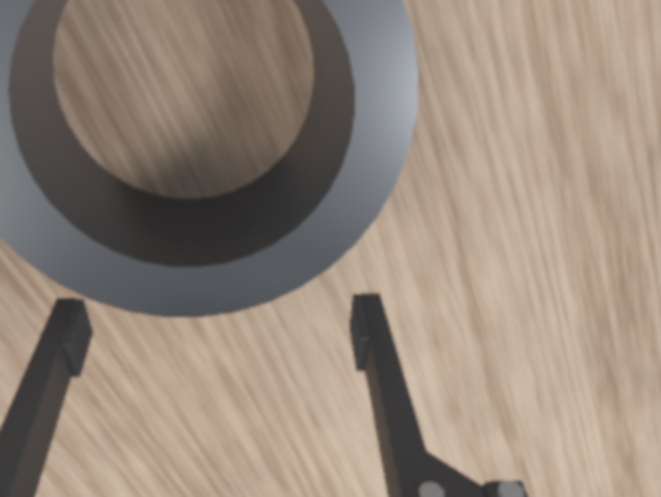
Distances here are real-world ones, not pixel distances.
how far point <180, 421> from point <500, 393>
5 inches
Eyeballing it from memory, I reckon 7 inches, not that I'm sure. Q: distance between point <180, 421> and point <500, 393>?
5 inches
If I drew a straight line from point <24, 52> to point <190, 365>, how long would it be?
5 inches
